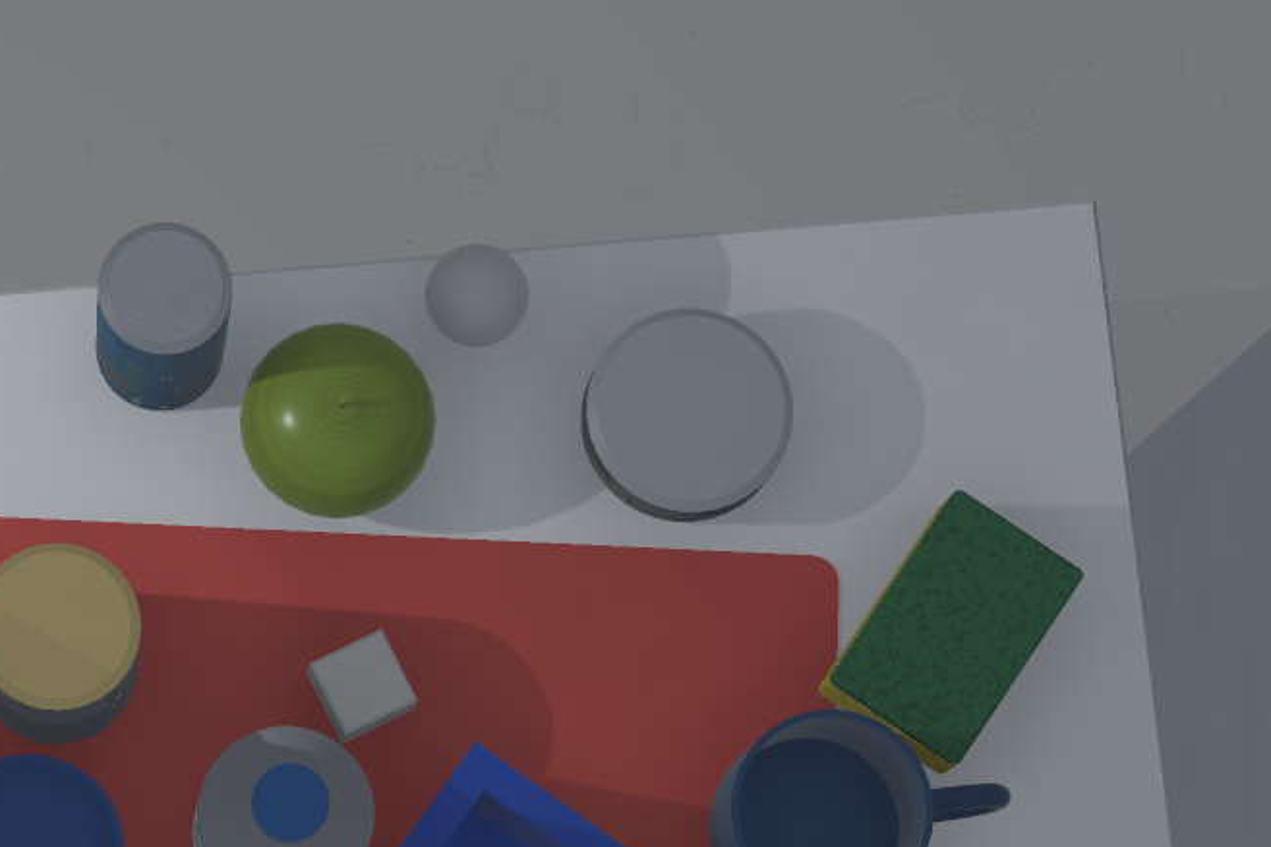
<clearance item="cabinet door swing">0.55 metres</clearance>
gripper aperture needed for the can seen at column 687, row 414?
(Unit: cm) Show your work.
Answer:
Depth ≈ 223.2 cm
Edge pixels: (597, 362), (775, 468)
Apparent span = √((775 − 597)² + (468 − 362)²) = 207 px
Focal length ≈ 5450 px
Physical span = depth × apparent span ÷ focal length = 223.2 × 207 ÷ 5450 = 8.5 cm
